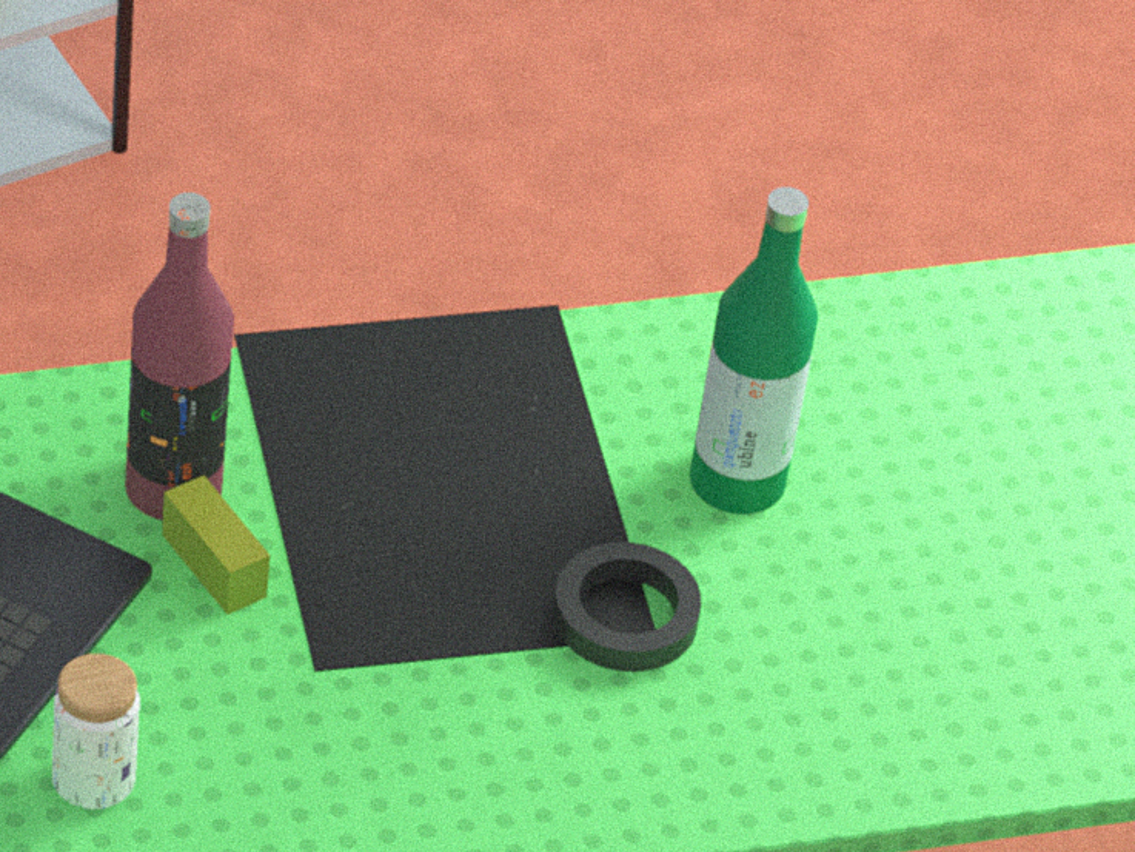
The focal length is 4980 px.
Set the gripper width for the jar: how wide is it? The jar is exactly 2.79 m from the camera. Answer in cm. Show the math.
Distance from the camera = 279.0 cm (your figure)
Opposite edges: (55, 729), (136, 732)
Size in the image = √((136 - 55)² + (732 - 729)²) = 81 px
Physical size = distance from the camera · size in the image / focal length = 279.0 · 81 / 4980 = 4.5 cm
